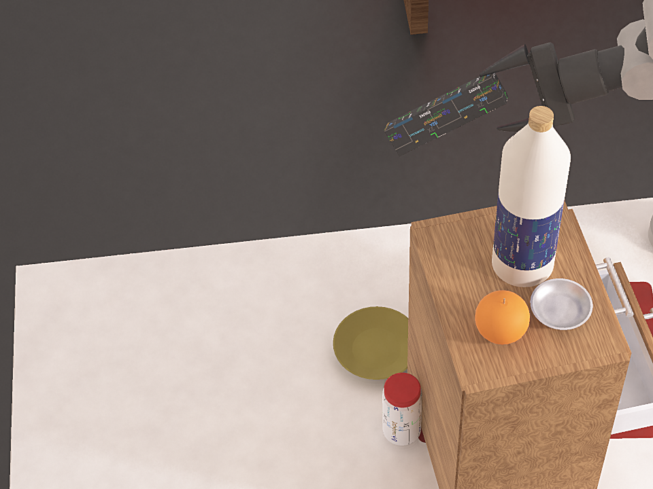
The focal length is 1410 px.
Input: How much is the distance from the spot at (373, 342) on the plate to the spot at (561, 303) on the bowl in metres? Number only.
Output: 0.54
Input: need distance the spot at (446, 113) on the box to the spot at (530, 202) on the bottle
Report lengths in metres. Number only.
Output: 0.49
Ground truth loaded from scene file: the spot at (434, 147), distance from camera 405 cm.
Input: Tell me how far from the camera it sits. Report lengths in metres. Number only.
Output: 4.05
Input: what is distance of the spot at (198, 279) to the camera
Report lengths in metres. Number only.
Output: 2.76
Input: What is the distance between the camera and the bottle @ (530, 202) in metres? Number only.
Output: 1.99
